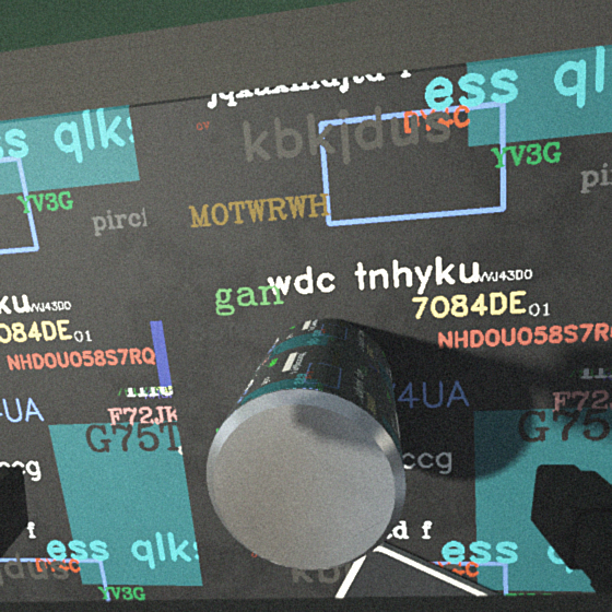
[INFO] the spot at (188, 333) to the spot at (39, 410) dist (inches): 4.5
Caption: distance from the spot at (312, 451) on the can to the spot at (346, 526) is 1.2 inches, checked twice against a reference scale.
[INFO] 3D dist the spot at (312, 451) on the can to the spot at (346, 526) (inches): 1.2
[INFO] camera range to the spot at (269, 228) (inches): 10.3
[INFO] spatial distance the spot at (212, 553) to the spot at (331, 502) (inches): 7
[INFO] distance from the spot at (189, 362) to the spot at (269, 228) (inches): 3.5
